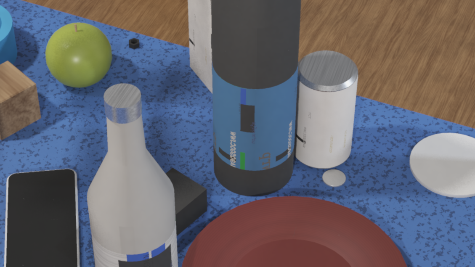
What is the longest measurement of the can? 0.13 m.
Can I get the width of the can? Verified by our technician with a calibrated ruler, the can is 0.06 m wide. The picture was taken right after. 0.06 m.
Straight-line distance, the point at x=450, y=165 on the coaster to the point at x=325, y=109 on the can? 0.16 m.
